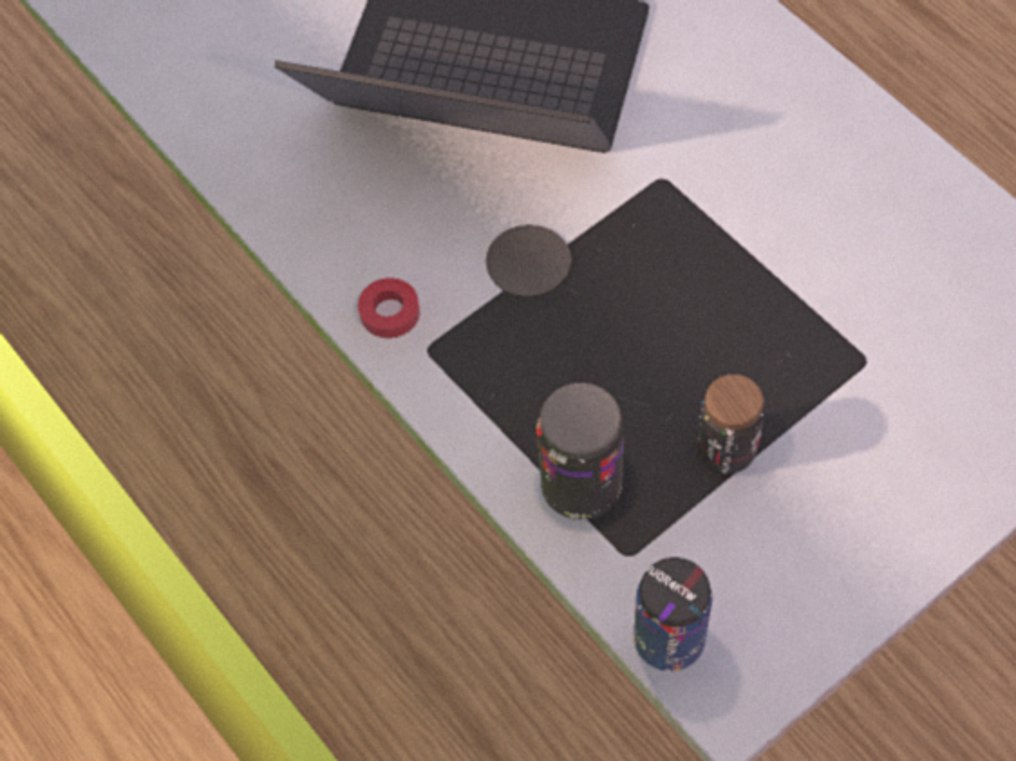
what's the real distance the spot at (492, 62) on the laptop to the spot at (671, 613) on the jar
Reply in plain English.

Roughly 76 cm in a straight line.

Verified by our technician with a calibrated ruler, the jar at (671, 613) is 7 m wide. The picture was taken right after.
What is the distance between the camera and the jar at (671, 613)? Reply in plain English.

The depth is 142 cm.

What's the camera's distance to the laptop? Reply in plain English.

I'd say 186 cm.

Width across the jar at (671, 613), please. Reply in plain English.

That 7 m doesn't fit this picture. I'd estimate 7 cm.

